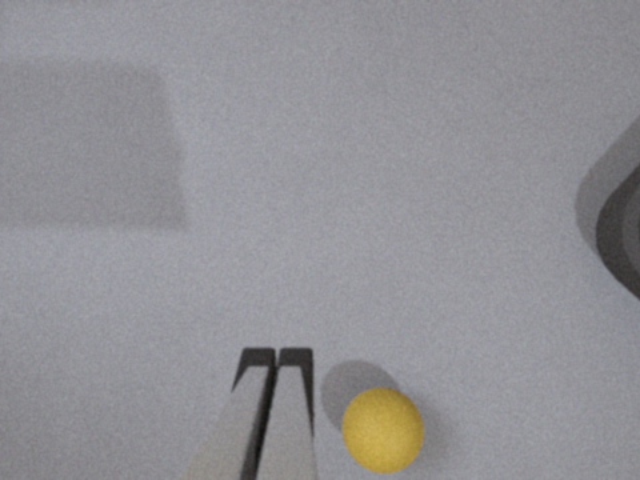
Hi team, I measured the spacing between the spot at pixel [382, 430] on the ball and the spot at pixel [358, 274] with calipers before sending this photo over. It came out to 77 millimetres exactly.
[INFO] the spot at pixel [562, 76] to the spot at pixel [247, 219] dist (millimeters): 176
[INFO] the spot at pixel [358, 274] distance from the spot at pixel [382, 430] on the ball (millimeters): 77
